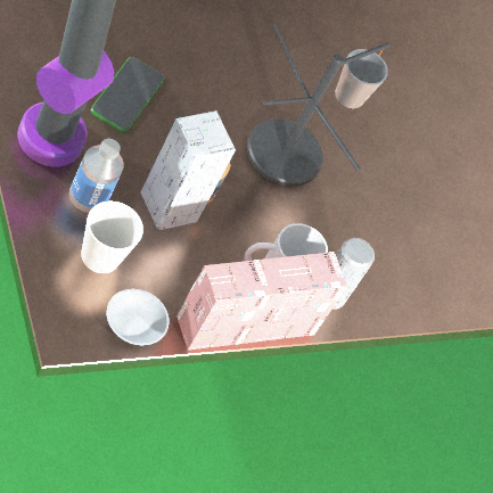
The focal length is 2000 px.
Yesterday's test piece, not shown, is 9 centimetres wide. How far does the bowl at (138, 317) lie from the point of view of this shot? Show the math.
Actual span ≈ 9.2 cm
Endpoints: (107, 317), (167, 317)
Span in pixels = 167 - 107 = 60 px
Distance = focal length * actual span / span in pixels = 2000 * 9.2 / 60 = 306.7 cm
